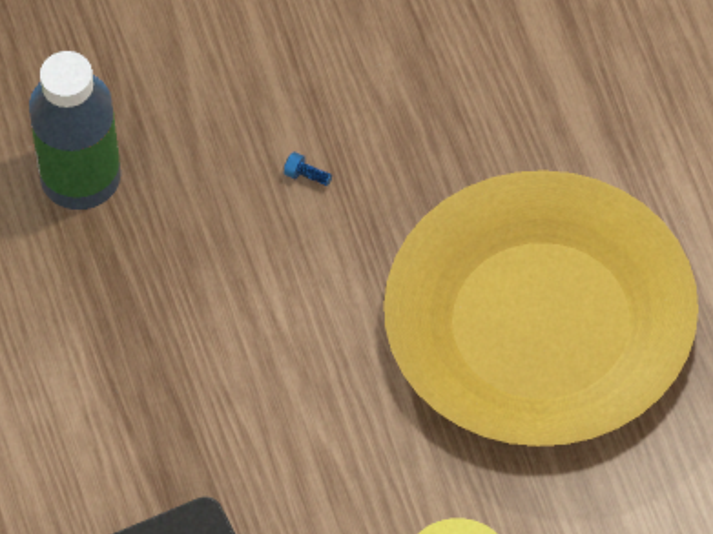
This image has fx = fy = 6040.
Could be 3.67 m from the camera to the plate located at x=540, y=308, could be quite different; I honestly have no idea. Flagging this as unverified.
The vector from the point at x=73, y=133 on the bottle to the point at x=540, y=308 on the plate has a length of 0.29 m.
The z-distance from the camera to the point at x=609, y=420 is 3.49 m.
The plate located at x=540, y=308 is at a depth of 3.54 m.
